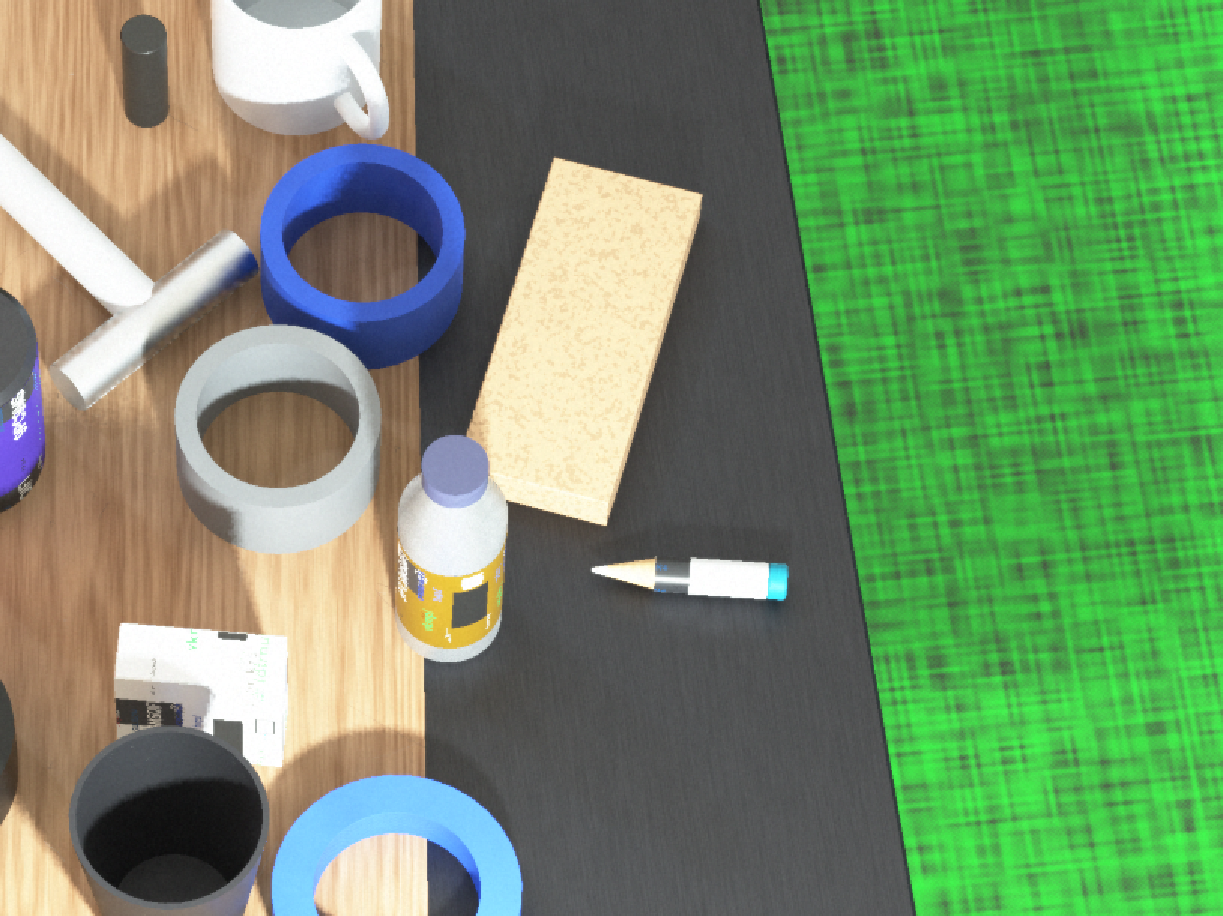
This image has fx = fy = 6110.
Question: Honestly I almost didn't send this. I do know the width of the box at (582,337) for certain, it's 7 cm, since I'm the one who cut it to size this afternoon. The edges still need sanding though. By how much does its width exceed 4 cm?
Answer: 3 cm.

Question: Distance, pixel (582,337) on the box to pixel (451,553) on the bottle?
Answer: Around 18 cm.

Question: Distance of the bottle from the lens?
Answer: Around 256 cm.

